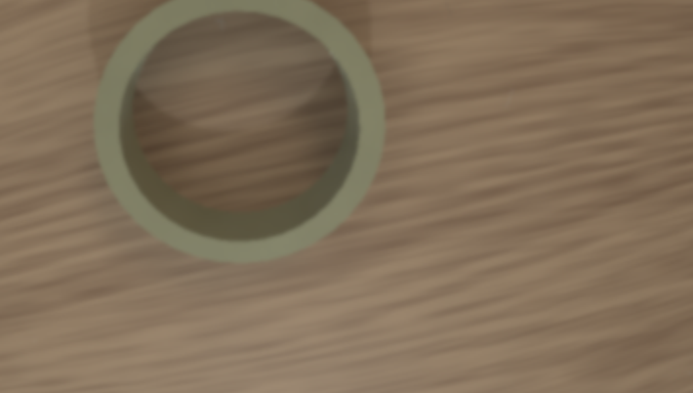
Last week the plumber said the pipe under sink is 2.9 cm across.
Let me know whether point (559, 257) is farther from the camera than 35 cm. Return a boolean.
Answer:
False
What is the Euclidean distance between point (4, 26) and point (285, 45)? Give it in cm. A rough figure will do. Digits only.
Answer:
10
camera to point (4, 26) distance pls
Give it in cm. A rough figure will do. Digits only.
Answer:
17
